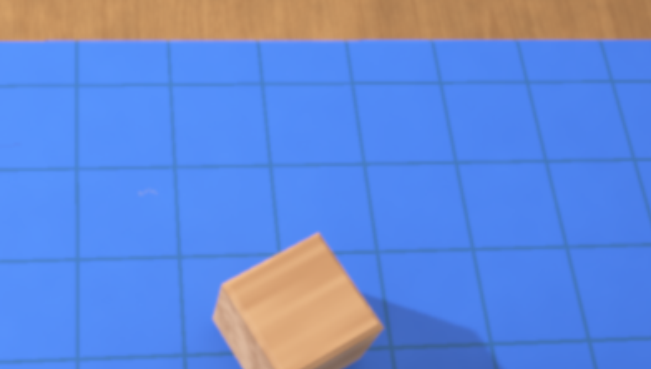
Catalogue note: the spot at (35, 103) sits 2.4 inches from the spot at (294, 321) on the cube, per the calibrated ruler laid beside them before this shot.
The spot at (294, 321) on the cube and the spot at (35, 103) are 2.4 inches apart.
